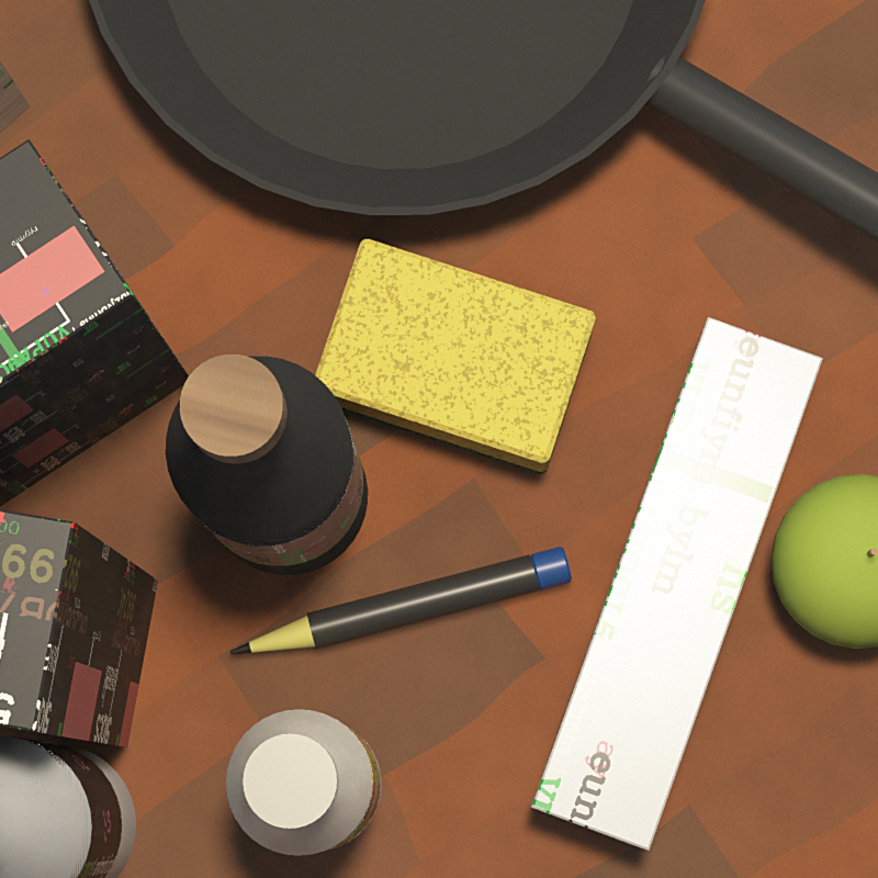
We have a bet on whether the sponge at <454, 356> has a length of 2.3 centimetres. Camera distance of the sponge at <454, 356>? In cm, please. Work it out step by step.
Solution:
Physical size ≈ 9.0 cm
Opposite edges: (335, 317), (571, 394)
Size in the image = √((571 − 335)² + (394 − 317)²) = 248 px
Focal length ≈ 2730 px
Distance = focal length × physical size / size in the image = 2730 × 9.0 / 248 = 99.1 cm
